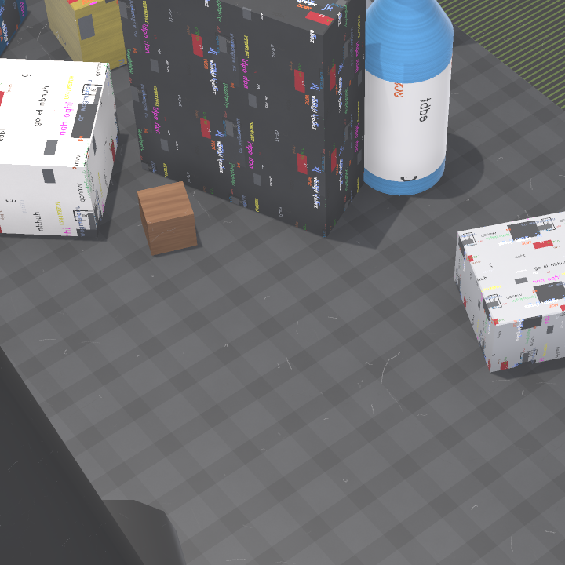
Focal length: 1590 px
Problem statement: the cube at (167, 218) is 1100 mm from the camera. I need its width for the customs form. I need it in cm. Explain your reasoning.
Distance from the camera = 110.0 cm (your figure)
Endpoints: (142, 223), (192, 212)
Size in pixels = √((192 - 142)² + (223 - 212)²) = 51 px
True size = distance from the camera · size in pixels / focal length = 110.0 · 51 / 1590 = 3.5 cm
